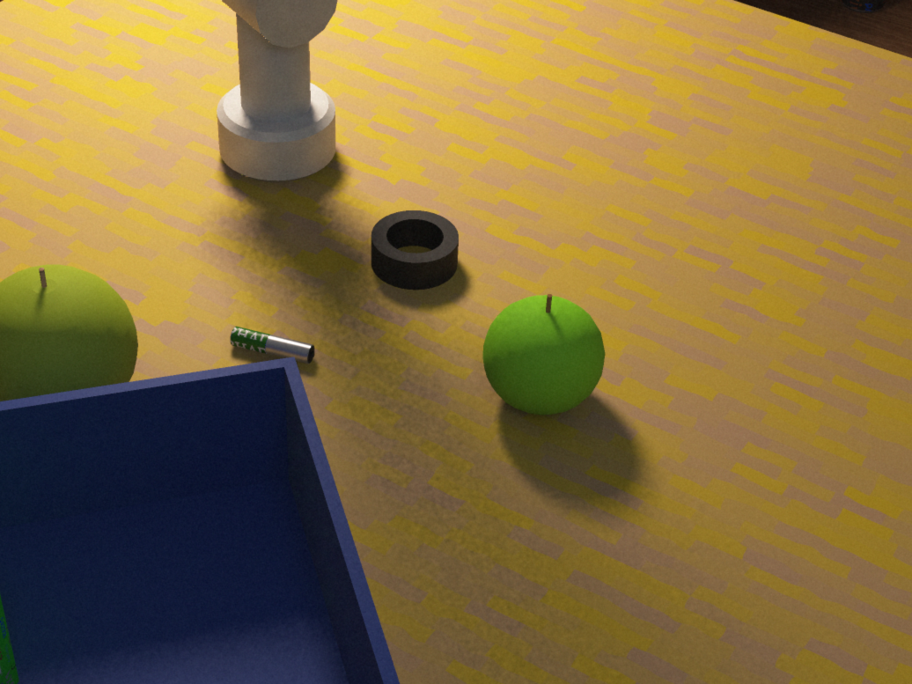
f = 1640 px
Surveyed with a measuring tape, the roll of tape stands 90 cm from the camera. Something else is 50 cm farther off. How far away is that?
140 cm.
